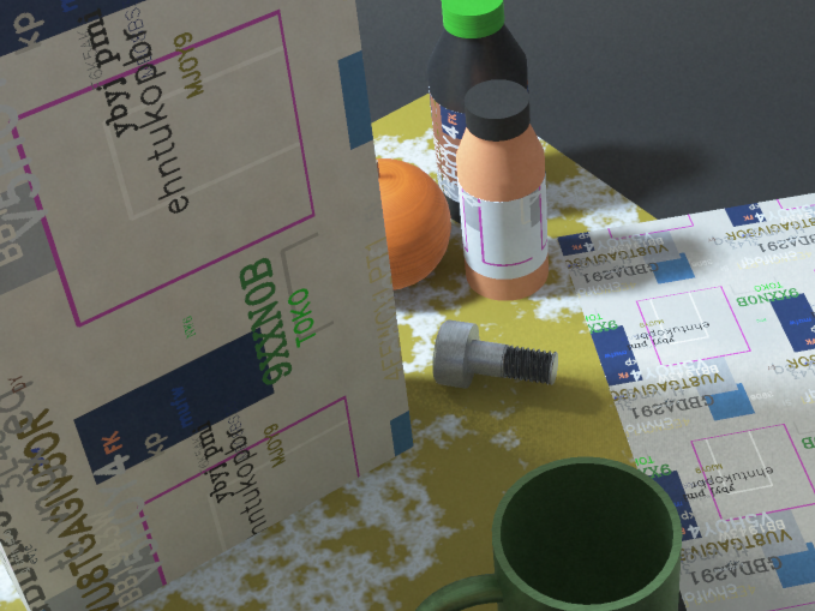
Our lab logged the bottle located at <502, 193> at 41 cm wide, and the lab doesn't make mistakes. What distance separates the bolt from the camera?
Approximately 684 mm
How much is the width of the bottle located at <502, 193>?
That 41 cm doesn't fit this picture. I'd estimate 41 mm.
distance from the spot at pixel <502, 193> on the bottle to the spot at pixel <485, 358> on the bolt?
Approximately 77 mm
